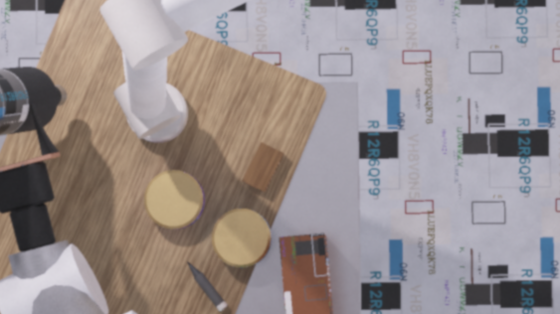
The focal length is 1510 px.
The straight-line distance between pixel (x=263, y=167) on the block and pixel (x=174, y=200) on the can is 0.4 ft.
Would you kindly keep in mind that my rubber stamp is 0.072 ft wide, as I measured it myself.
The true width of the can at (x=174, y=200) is 0.3 ft.
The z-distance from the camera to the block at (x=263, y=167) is 7.1 ft.
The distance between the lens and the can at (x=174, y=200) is 7.1 ft.
